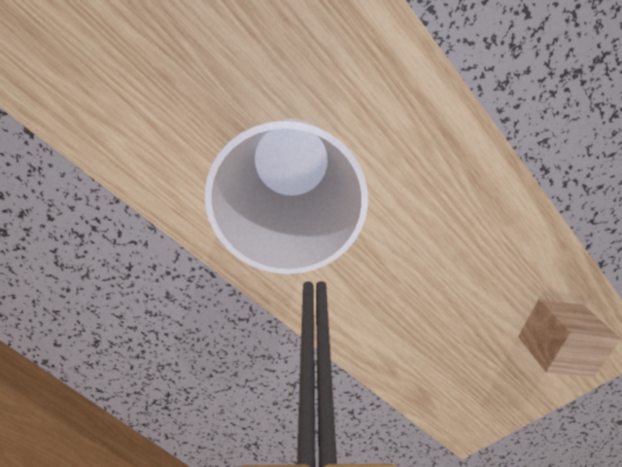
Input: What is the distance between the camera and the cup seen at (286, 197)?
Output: It's 25.7cm away.
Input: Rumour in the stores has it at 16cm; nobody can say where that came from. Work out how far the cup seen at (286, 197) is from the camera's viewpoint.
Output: Roughly 25.7cm from the viewpoint.
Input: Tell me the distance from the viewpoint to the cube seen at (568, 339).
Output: 27.5cm.
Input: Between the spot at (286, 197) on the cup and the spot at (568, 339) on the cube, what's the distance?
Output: Estimated: 23.7cm.
